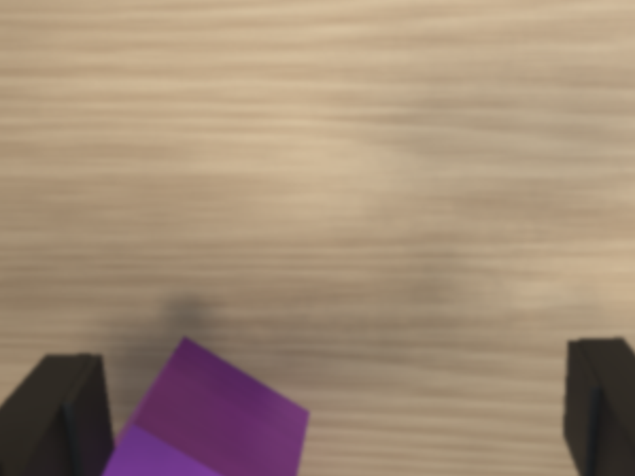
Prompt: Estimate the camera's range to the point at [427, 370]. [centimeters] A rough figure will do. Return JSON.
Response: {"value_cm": 19}

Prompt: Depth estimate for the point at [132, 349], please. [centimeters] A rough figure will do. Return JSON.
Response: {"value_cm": 20}

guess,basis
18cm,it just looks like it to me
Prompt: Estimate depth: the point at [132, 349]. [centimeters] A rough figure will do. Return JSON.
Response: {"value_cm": 20}

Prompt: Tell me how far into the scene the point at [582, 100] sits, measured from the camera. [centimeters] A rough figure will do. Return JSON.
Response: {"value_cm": 16}

